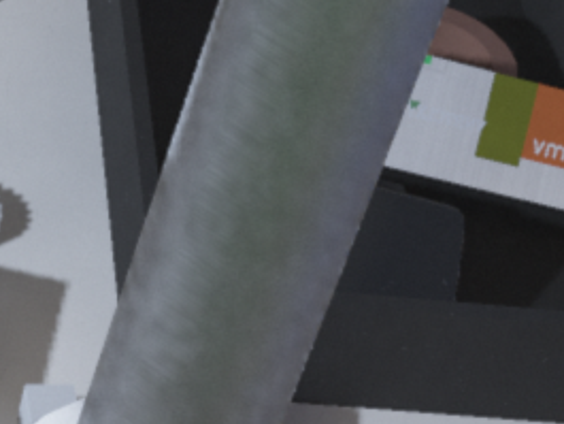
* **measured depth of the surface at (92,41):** 1.8 meters
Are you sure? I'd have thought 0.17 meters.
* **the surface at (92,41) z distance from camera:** 1.8 meters
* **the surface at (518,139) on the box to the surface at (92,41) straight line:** 0.3 meters
